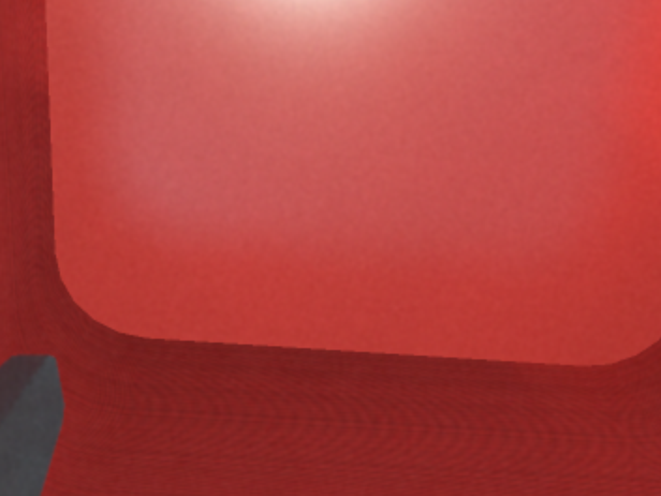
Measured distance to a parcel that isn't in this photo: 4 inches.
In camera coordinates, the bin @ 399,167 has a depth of 8 inches.
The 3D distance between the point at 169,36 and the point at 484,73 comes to 3 inches.
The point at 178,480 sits 6 inches from the camera.
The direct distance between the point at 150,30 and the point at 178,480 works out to 4 inches.
